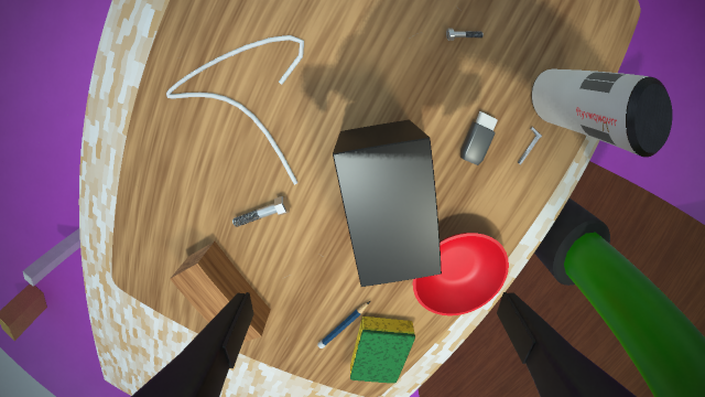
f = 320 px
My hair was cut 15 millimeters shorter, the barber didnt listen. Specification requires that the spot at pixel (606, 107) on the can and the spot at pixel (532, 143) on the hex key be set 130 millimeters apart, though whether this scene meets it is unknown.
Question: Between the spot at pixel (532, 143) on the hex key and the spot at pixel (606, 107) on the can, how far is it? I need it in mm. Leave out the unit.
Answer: 117

